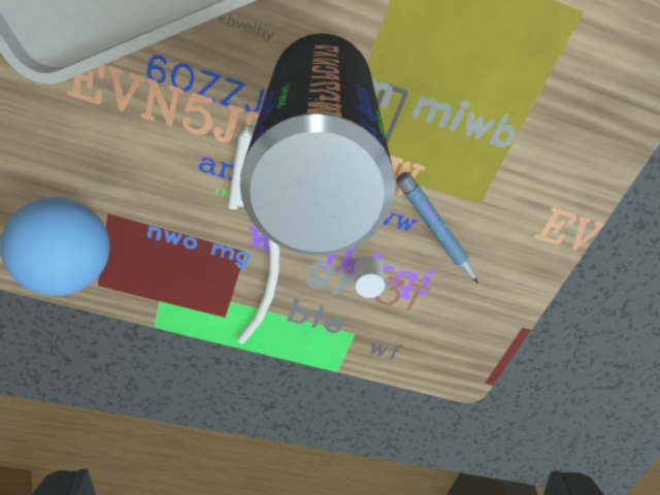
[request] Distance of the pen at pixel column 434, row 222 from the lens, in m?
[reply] approximately 0.334 m
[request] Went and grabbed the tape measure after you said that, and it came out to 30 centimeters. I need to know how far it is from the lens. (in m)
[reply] 0.3 m
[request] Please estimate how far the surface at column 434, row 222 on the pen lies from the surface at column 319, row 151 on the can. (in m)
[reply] approximately 0.153 m
